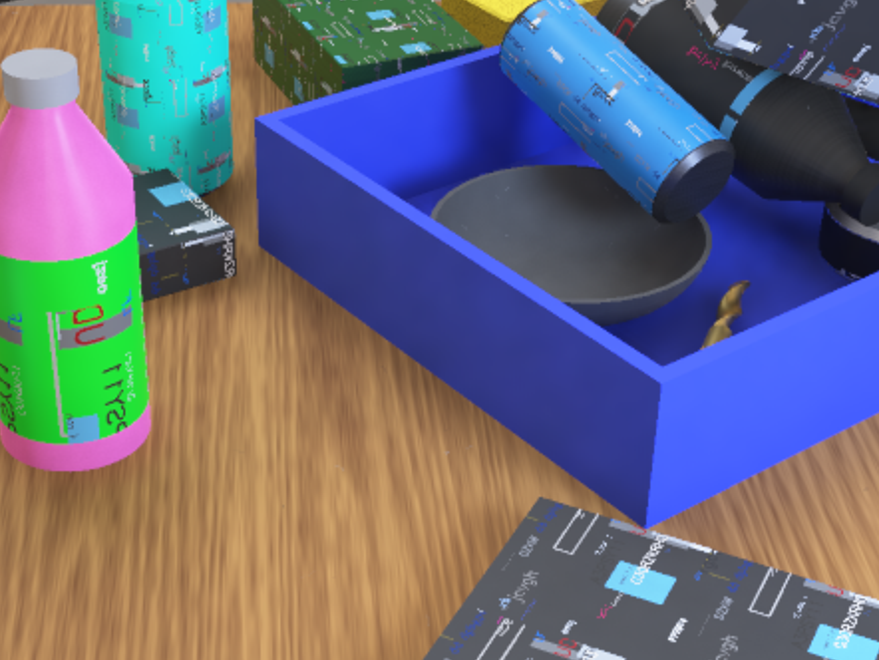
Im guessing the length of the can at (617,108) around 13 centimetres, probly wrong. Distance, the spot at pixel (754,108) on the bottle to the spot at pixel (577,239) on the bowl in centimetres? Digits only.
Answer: 11.4
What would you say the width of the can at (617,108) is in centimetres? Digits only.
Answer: 5.2
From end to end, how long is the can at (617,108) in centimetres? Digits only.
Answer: 14
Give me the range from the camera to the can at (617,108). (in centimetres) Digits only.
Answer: 90.7
